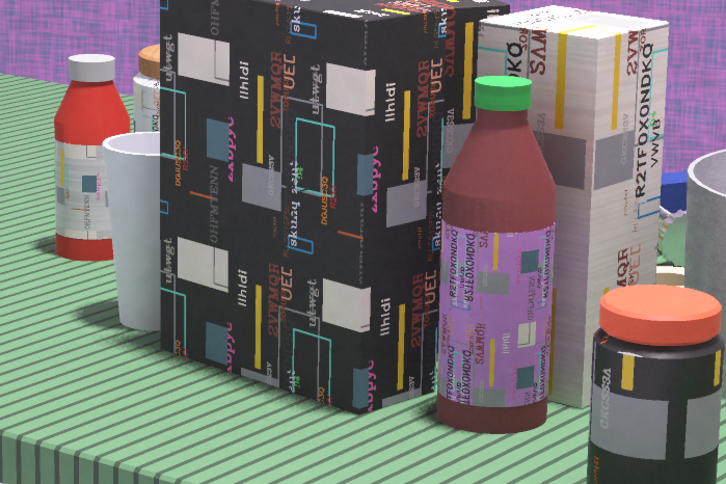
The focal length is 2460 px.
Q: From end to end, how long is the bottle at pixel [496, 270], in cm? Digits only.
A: 19
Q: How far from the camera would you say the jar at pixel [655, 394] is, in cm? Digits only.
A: 117.6
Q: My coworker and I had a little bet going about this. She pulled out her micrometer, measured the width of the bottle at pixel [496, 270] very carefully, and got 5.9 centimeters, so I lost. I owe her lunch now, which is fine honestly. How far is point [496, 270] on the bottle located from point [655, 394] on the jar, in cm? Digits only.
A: 14.5
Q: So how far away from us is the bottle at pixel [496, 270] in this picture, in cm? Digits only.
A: 129.2
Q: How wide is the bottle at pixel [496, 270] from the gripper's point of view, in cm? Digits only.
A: 5.9
